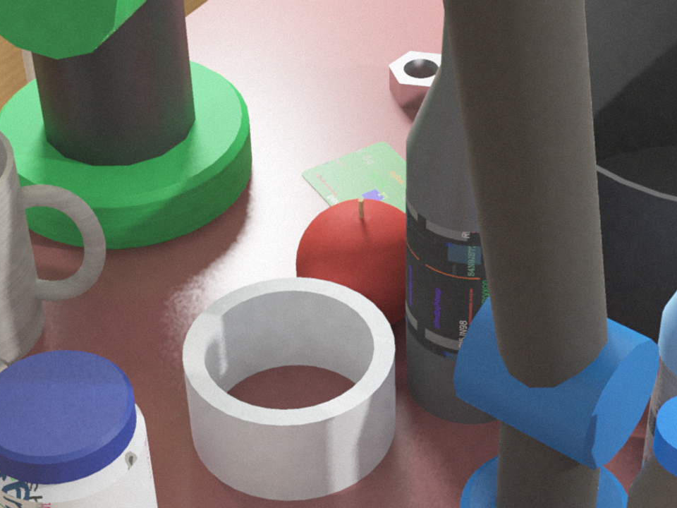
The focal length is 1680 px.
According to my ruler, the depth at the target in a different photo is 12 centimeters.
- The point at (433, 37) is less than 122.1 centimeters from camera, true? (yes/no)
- Yes.
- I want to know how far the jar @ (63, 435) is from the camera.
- 61 centimeters.
